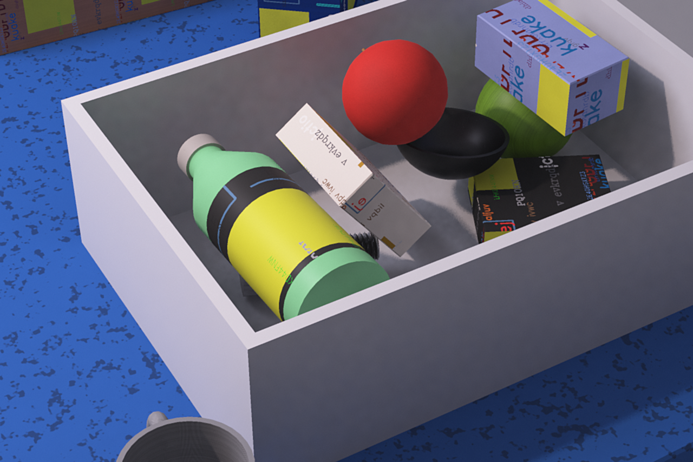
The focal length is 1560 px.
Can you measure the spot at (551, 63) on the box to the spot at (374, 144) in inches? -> 6.9 inches
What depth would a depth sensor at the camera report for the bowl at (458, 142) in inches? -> 43.3 inches
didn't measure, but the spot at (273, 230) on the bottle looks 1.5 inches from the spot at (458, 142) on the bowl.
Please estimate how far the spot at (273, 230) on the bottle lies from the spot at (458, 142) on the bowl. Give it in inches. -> 9.3 inches
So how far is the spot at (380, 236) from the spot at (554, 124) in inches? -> 5.9 inches
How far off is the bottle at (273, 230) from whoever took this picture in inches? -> 35.7 inches
